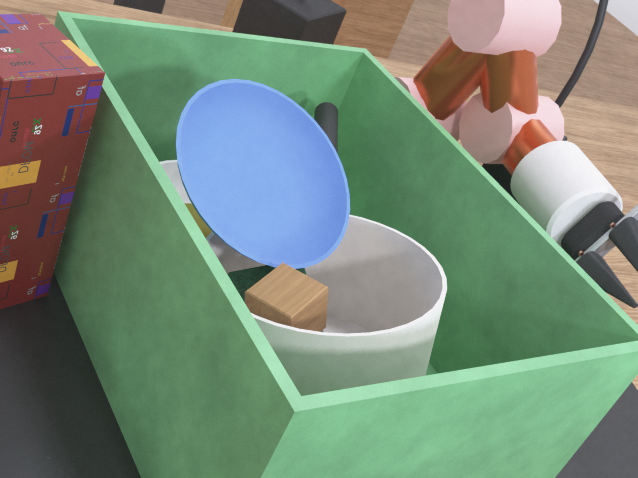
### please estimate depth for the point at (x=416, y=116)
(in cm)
77.6 cm

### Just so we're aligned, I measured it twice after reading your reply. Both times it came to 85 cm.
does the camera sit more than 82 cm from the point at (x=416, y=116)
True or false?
True

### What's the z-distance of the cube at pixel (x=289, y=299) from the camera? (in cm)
61.3 cm

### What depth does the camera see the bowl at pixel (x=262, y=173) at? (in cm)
72.1 cm

